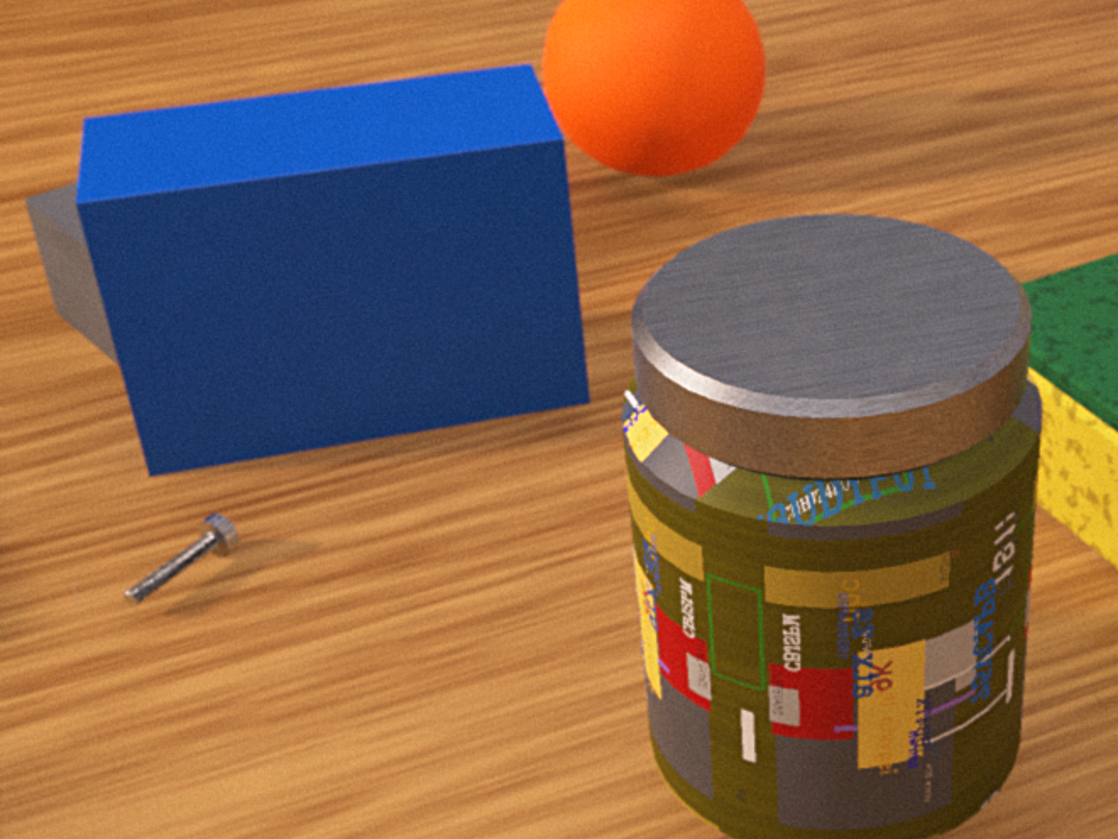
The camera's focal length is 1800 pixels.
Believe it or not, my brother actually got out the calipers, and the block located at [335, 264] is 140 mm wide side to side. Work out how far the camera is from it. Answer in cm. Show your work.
True size = 14.0 cm (as stated)
Endpoints: (102, 299), (573, 240)
Size in pixels = √((573 − 102)² + (299 − 240)²) = 475 px
Distance = focal length × true size / size in pixels = 1800 × 14.0 / 475 = 53.1 cm
